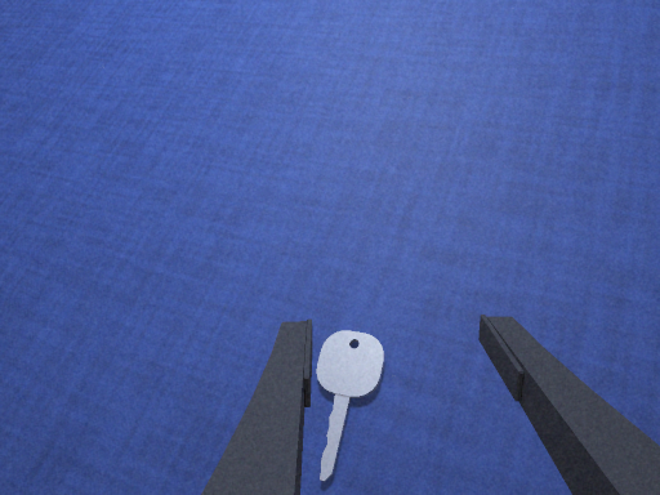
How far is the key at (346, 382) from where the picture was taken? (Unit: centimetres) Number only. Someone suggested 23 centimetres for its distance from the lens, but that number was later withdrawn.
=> 19.8
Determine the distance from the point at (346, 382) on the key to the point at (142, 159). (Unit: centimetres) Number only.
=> 18
